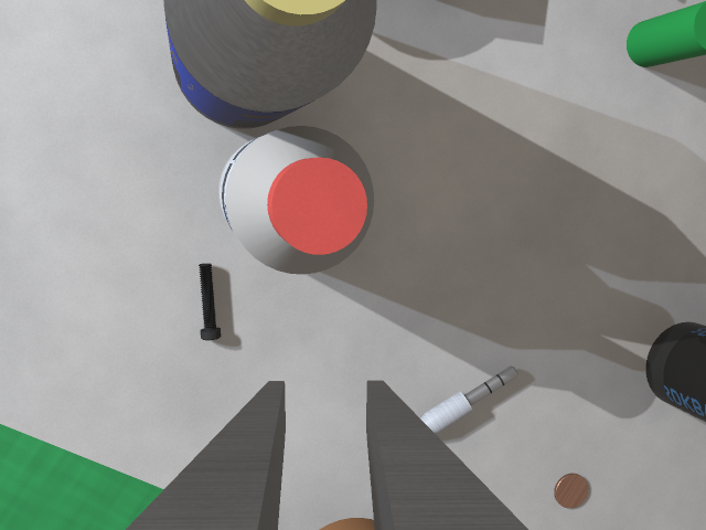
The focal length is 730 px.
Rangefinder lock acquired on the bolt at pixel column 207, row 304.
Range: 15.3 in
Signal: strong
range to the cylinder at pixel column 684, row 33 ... 15 in.
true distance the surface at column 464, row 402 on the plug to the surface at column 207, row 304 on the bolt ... 6.2 in.
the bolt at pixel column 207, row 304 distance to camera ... 15.3 in.
